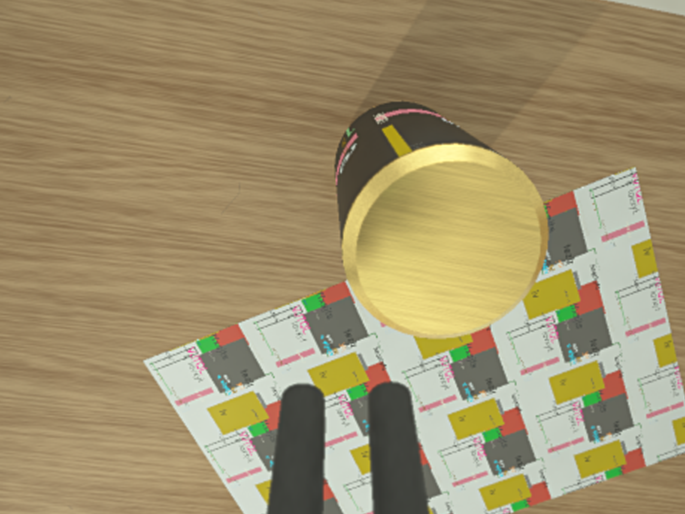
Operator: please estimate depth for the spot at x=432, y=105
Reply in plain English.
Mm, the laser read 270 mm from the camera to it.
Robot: Along the camera's viewing axis, the spot at x=432, y=105 is 270 mm out.
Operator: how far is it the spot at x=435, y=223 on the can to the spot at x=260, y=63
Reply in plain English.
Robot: In the real scene, the spot at x=435, y=223 on the can and the spot at x=260, y=63 are separated by 145 mm, point to point.
